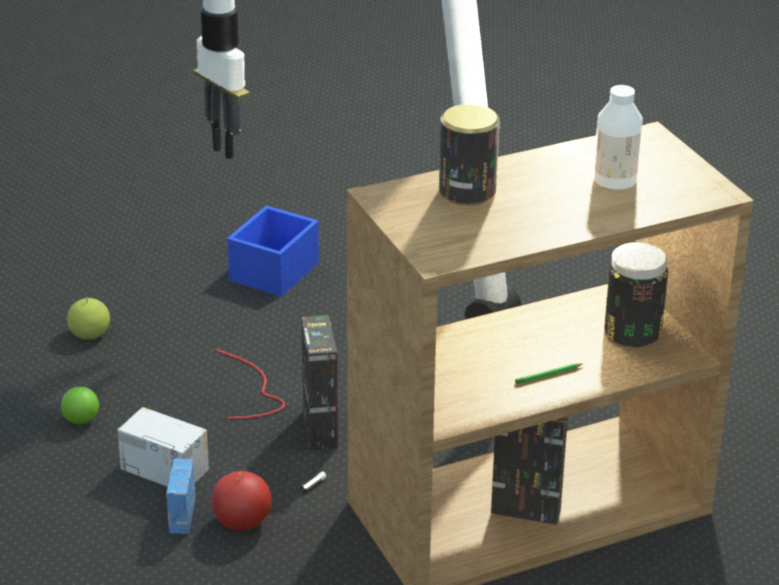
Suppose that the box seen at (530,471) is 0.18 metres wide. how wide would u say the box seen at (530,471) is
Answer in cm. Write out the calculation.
Actual size ≈ 18.0 cm (given)
There's nothing to calculate: the width is 18.0 cm.
